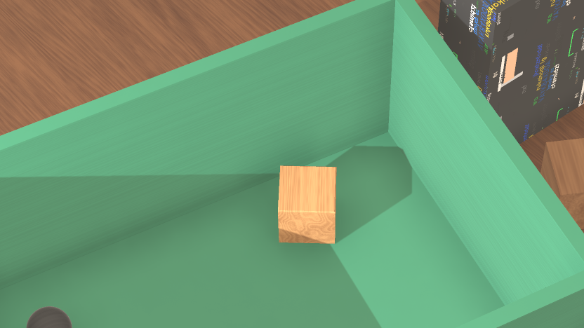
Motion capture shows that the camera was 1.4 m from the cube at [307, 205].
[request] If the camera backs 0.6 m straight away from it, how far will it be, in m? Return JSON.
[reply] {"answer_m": 2}
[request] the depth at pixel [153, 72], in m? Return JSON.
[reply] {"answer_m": 1.55}
